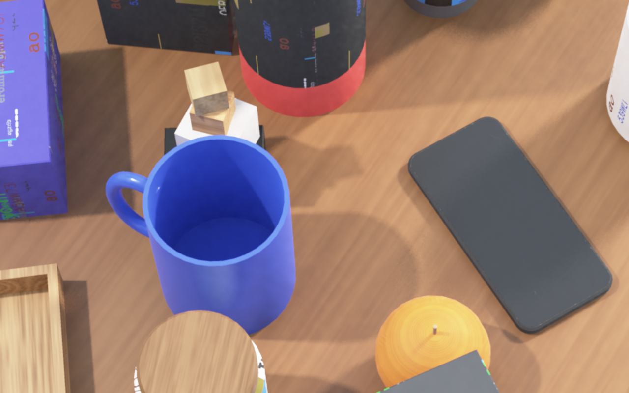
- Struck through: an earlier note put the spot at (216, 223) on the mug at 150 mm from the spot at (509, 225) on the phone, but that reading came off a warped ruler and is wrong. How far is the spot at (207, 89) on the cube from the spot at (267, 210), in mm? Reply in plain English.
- It's about 102 mm.
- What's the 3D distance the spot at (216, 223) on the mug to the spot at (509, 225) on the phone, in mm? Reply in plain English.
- They're about 197 mm apart.
